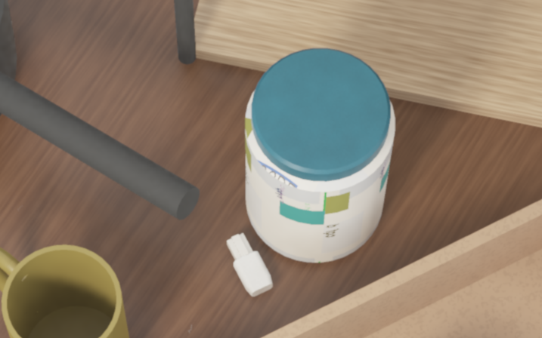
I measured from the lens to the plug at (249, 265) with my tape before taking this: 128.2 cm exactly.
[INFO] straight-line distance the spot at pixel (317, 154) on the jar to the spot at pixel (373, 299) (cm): 10.1
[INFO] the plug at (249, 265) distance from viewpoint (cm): 128.2
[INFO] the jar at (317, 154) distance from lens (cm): 116.8
